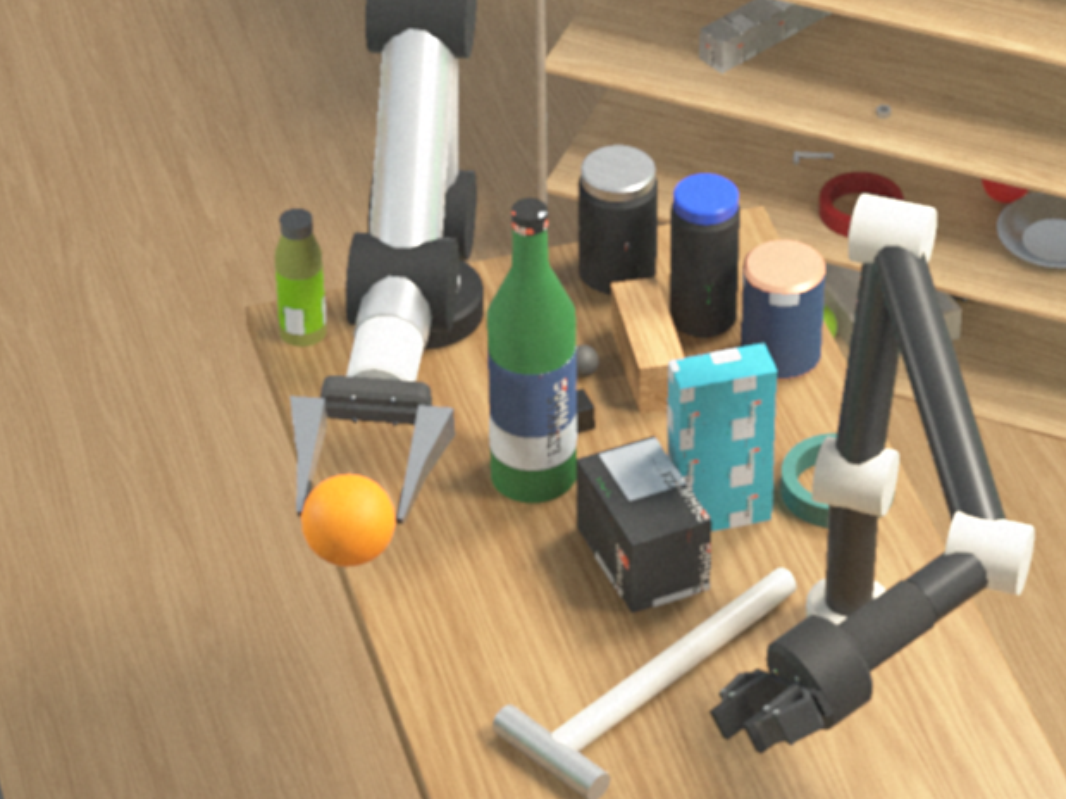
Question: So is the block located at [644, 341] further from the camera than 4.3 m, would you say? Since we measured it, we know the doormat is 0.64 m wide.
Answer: no

